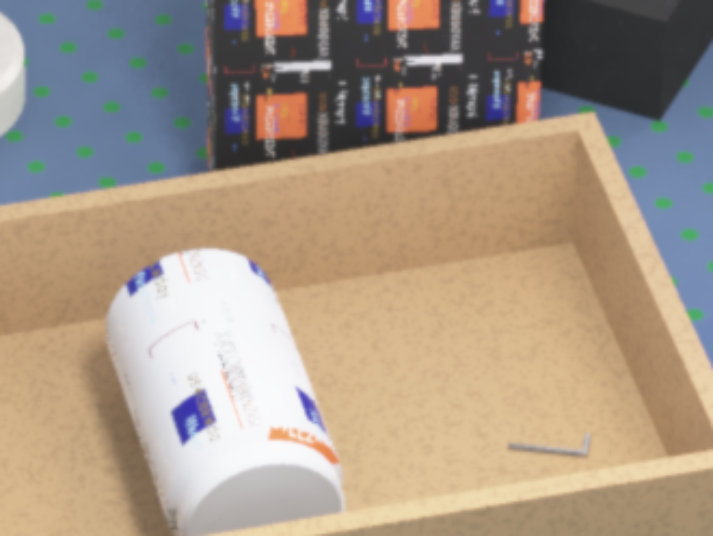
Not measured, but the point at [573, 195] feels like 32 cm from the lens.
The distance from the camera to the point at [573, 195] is 277 cm.
